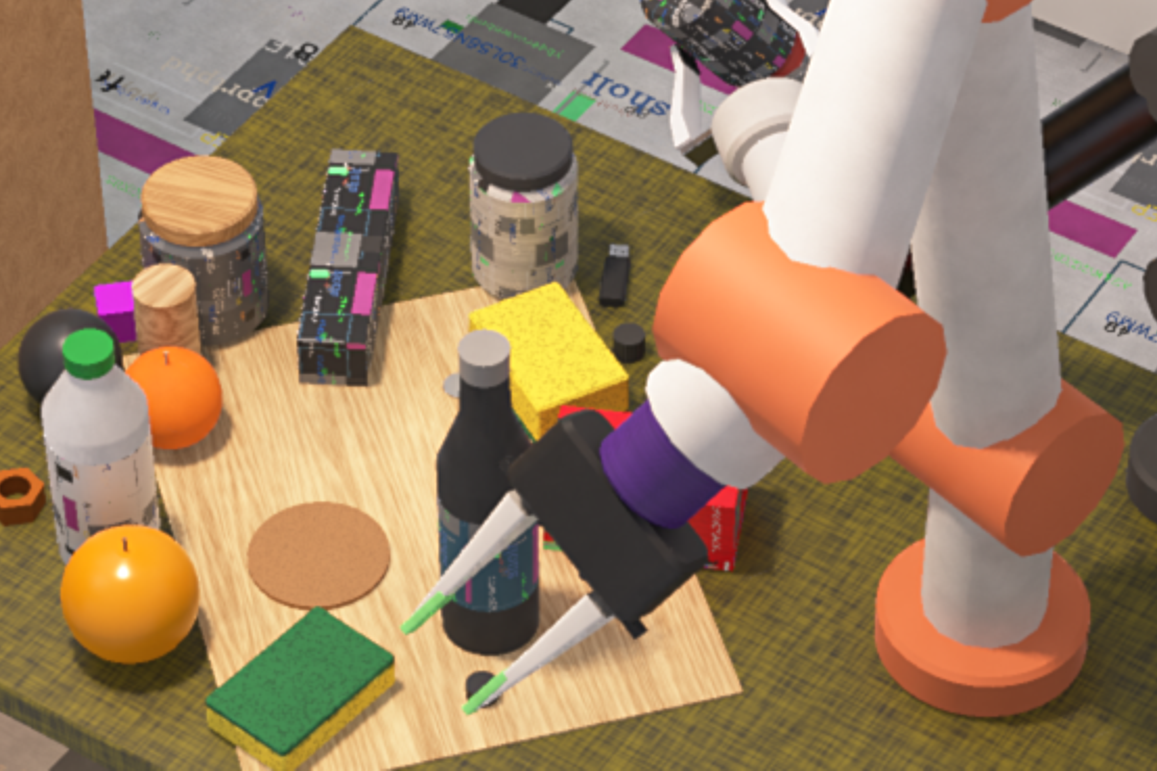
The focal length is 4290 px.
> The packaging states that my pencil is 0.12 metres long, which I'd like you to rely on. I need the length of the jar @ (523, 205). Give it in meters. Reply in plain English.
Somewhere around 0.12 metres.
